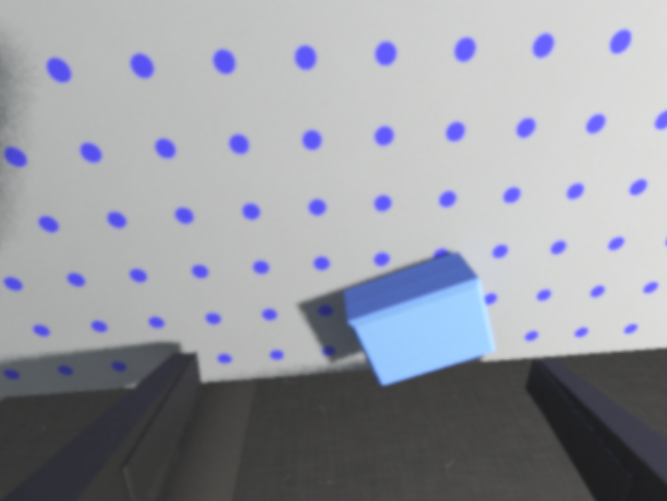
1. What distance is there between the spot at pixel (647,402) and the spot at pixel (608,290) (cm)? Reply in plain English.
That's roughly 38.8 centimeters.
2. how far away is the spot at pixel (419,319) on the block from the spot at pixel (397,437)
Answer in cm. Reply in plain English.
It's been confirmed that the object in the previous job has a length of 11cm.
The distance is about 31.1 centimeters.
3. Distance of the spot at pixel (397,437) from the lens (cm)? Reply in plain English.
About 34.3 centimeters.
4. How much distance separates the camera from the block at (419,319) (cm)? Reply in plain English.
About 8.8 centimeters.
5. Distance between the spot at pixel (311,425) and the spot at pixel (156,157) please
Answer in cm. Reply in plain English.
Just about 35.1 centimeters.
